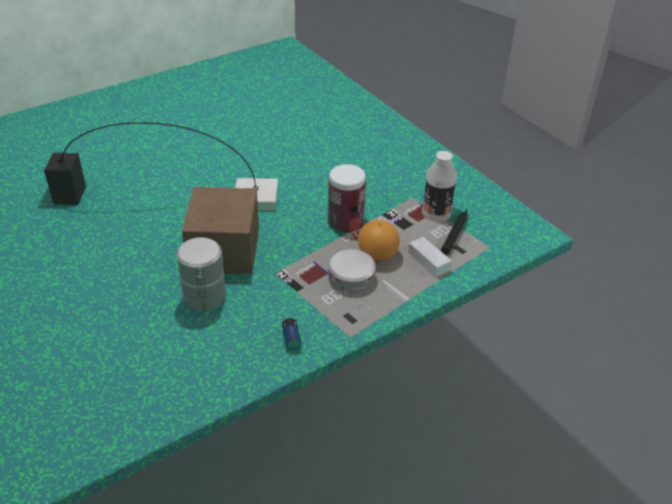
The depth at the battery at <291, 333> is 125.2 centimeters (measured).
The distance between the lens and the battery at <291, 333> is 125.2 centimeters.
